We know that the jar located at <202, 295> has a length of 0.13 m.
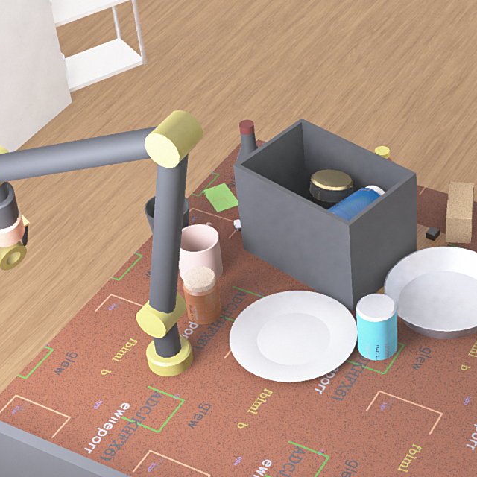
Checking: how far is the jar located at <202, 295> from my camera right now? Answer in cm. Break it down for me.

Physical size = 13.0 cm (as stated)
Edge pixels: (197, 266), (207, 323)
Size in pixels = √((207 − 197)² + (323 − 266)²) = 58 px
Focal length ≈ 1260 px
Depth = focal length × physical size / size in pixels = 1260 × 13.0 / 58 = 282.4 cm
